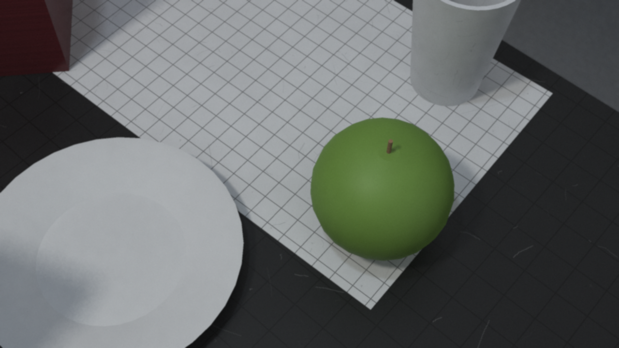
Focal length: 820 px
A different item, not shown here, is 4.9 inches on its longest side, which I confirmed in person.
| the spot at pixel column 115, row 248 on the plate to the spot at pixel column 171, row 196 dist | 1.8 inches |
